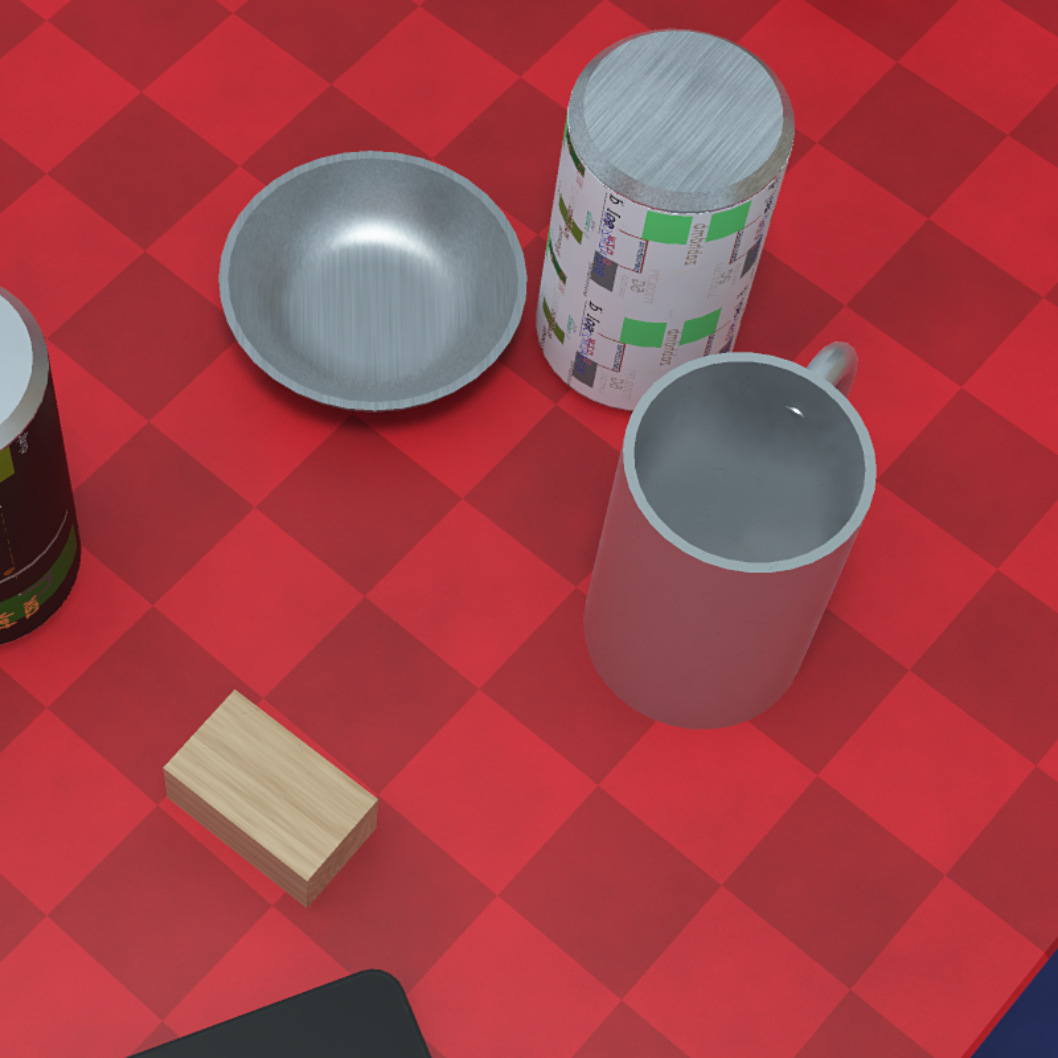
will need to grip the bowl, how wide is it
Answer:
In reality, the bowl is 10 centimeters wide.
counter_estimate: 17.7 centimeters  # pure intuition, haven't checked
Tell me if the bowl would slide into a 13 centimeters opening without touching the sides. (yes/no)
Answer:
yes
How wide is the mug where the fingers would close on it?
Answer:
The width across the mug works out to 6.6 centimeters.
